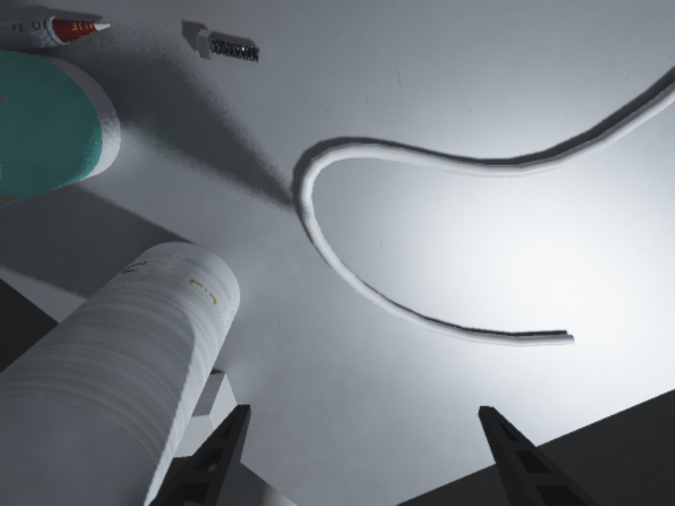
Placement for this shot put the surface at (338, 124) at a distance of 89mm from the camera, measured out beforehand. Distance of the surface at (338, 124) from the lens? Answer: 89mm
